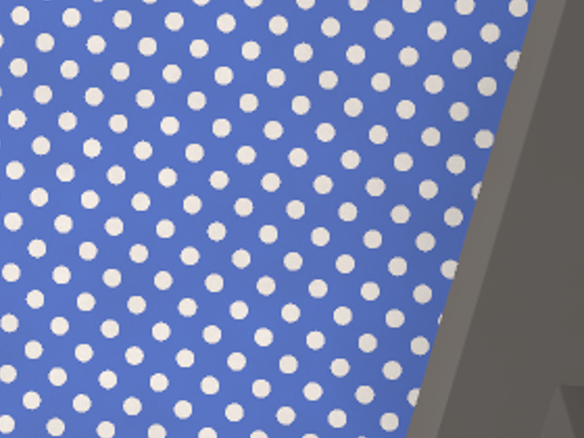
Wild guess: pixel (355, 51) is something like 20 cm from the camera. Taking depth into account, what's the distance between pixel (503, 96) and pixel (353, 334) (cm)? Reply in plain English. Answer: My estimate is 8.1 cm.
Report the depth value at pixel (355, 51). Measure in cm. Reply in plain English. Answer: That's 31.5 cm.
